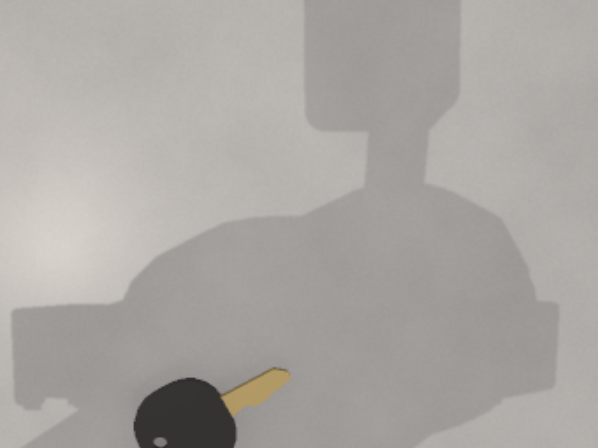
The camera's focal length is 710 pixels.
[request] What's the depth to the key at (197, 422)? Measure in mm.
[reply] 189
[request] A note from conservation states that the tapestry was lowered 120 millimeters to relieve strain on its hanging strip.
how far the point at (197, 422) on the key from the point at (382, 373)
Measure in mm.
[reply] 52
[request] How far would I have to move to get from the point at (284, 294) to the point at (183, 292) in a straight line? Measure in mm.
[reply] 27
